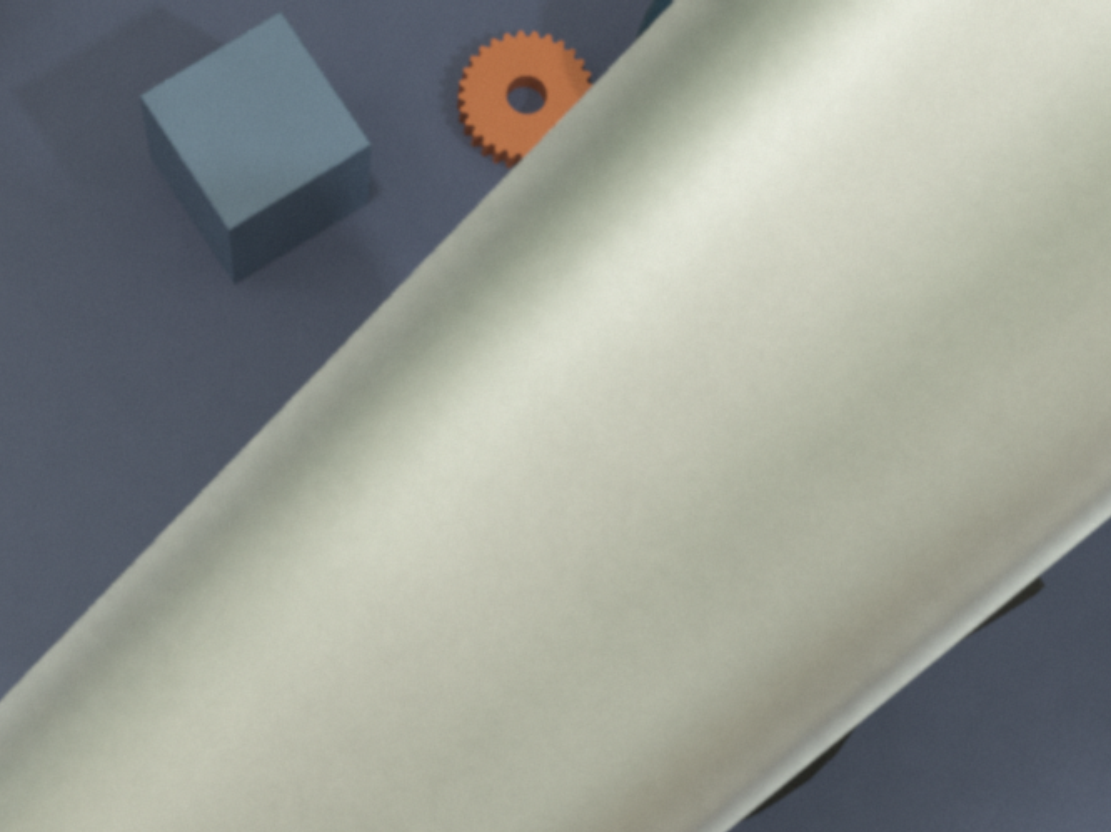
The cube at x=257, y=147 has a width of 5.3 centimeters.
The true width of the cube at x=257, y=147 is 5.3 centimeters.
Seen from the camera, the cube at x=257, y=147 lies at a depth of 67 centimeters.
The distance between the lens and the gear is 71.4 centimeters.
